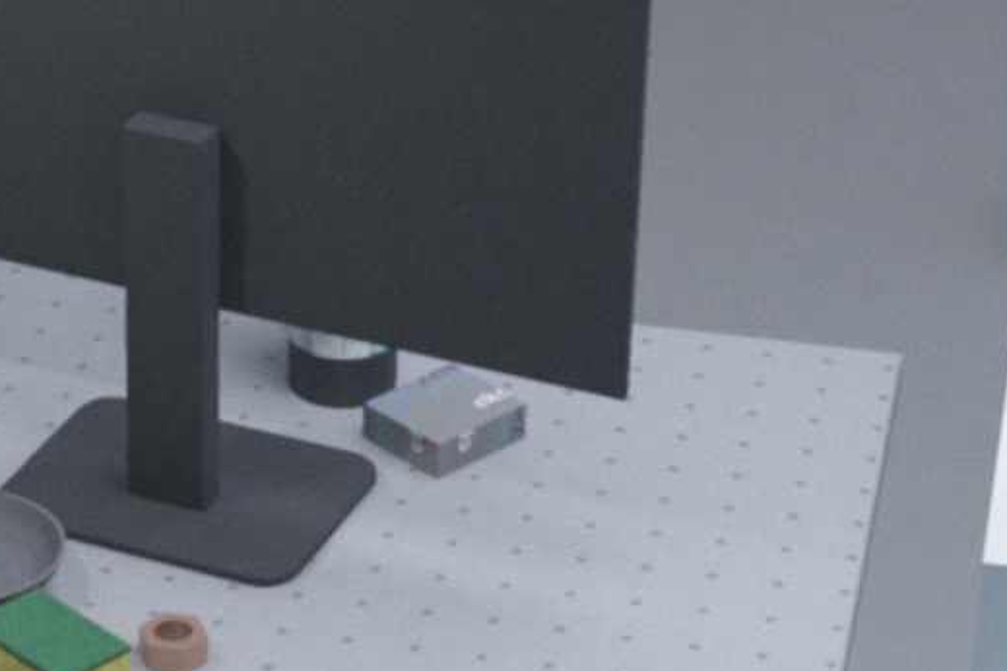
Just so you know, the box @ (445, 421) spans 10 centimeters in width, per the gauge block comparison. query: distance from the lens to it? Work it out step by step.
Real size ~ 10.0 cm (given)
Edge pixels: (383, 448), (505, 393)
Size in the image = sqrt((505 - 383)**2 + (448 - 393)**2) = 134 px
Focal length ~ 4000 px
Depth = focal length * real size / size in the image = 4000 * 10.0 / 134 = 298.5 cm
